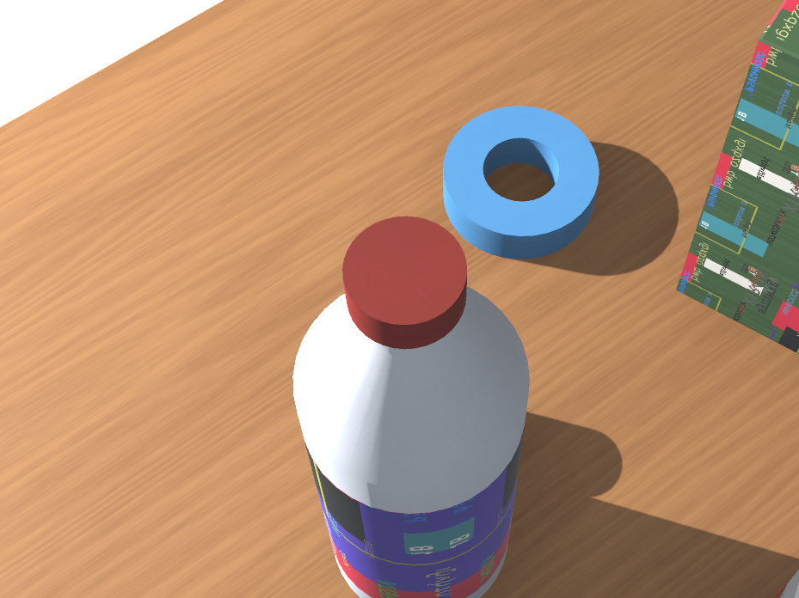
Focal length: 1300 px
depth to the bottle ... 0.34 meters.
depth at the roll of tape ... 0.56 meters.
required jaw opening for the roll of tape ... 0.06 meters.
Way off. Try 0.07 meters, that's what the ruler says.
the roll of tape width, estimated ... 0.07 meters.
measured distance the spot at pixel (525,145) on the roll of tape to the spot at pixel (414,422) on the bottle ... 0.27 meters.
